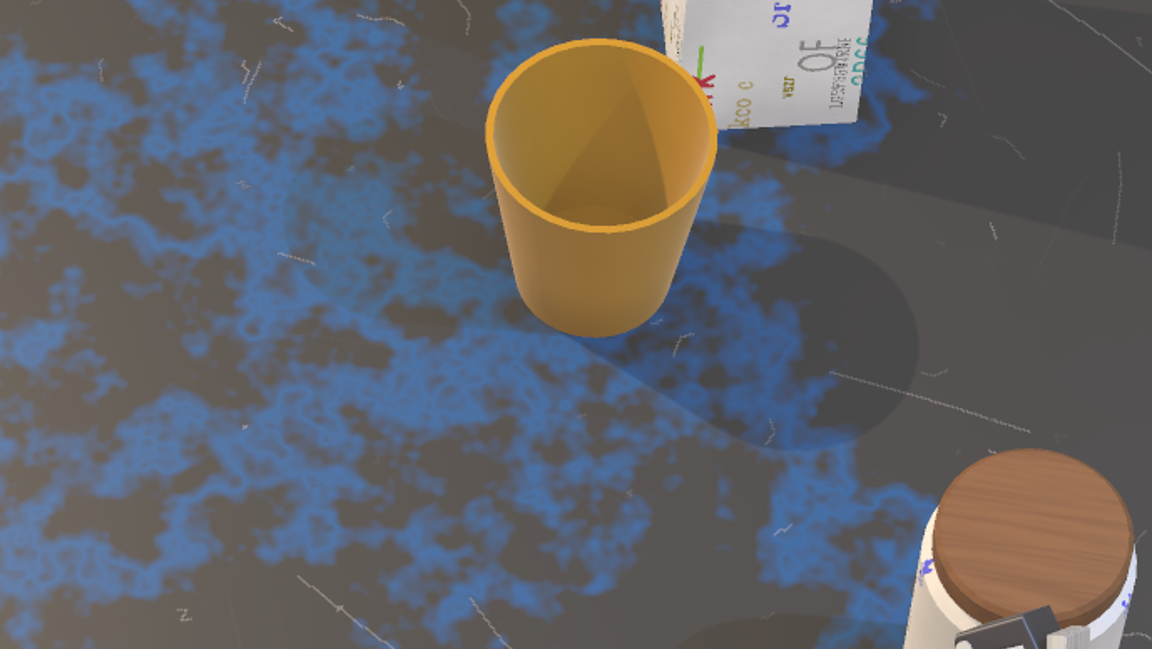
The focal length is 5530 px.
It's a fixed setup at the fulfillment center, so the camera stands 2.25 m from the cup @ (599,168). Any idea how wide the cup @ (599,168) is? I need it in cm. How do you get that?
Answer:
Depth ~ 225.0 cm (given)
Opposite edges: (501, 208), (713, 162)
Size in the image = sqrt((713 - 501)**2 + (208 - 162)**2) = 217 px
Physical size = depth * size in the image / focal length = 225.0 * 217 / 5530 = 8.8 cm
